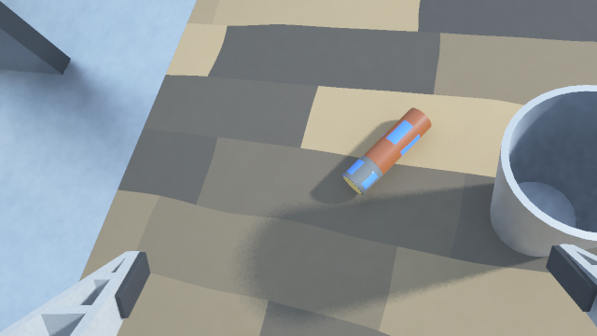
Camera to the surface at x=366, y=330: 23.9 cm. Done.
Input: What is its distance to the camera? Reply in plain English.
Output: Using the given value, 23.9 cm.
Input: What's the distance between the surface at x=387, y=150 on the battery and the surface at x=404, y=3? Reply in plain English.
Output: Straight line: 13.6 cm.
